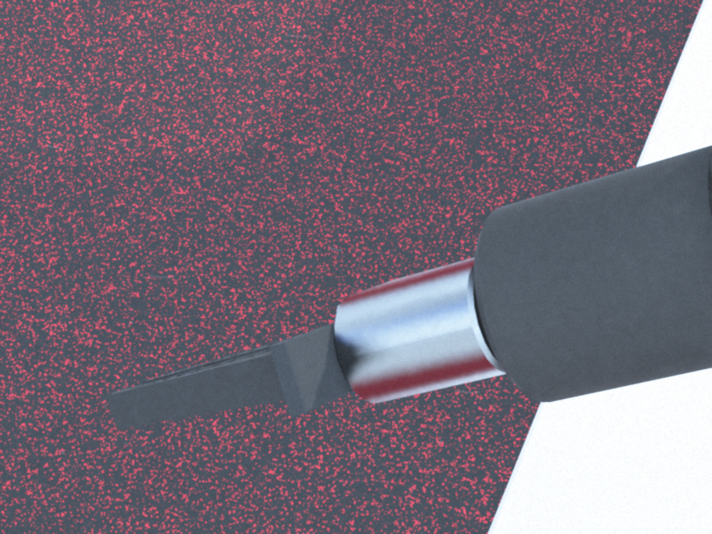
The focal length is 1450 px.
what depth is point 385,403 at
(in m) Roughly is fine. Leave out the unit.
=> 1.35
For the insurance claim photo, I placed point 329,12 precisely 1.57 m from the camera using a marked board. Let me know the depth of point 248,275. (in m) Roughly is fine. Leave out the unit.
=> 1.41
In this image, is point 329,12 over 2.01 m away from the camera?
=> No.
